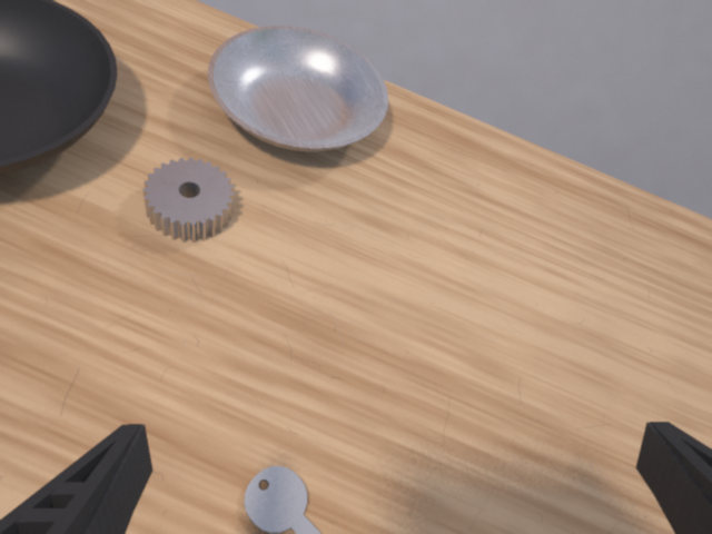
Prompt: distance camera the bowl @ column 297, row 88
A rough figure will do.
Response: 33 centimeters

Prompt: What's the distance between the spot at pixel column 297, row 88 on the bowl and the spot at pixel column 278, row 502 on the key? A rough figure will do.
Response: 23 centimeters

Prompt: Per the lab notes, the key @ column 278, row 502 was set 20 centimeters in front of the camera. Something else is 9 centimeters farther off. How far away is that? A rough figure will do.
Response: 29 centimeters

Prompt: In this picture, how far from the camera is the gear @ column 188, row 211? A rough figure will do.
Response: 25 centimeters

